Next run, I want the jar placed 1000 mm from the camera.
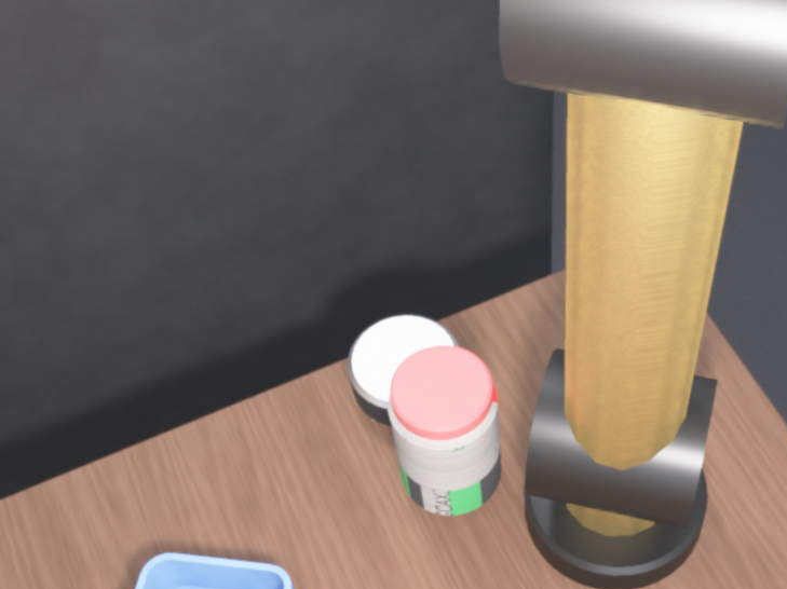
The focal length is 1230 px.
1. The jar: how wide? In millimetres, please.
70
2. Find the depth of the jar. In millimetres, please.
786
